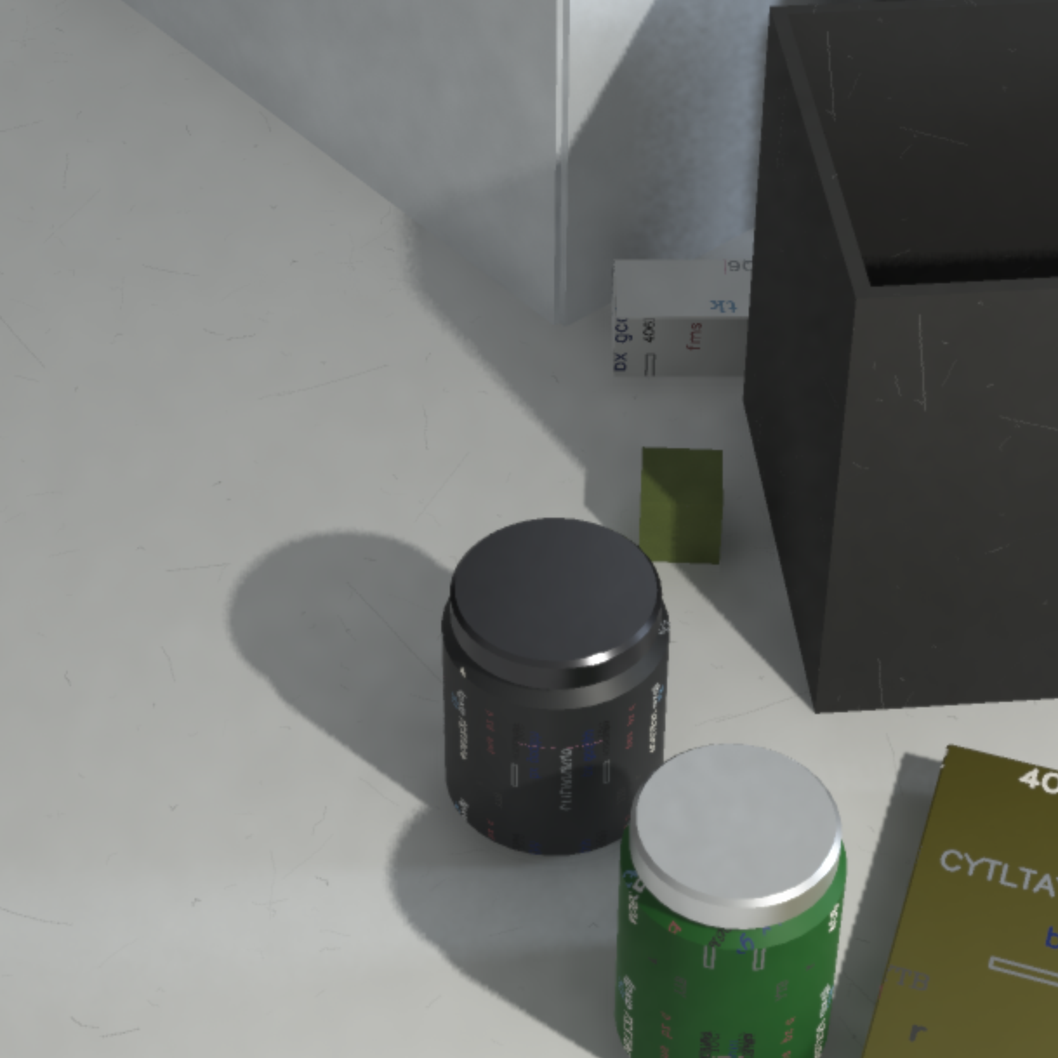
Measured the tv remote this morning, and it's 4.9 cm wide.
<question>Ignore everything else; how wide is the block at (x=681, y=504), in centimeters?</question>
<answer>About 3.5 cm</answer>
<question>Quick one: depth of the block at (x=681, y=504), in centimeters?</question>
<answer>About 114.3 cm</answer>
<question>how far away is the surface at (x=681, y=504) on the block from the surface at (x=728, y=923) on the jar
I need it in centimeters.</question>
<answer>About 28.6 cm</answer>
